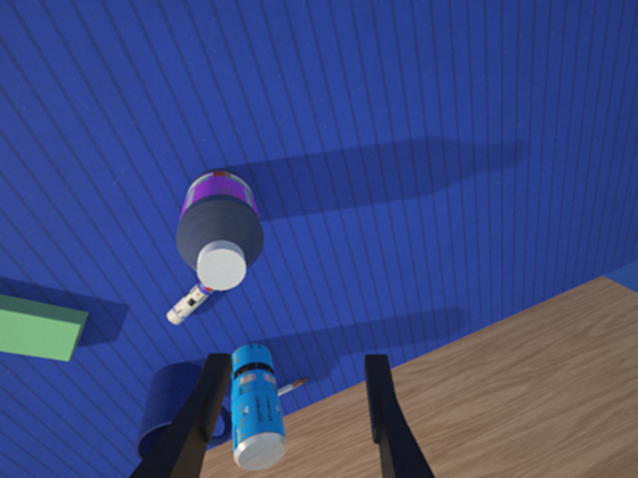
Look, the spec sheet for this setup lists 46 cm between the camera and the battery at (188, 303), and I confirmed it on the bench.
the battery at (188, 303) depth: 46 cm
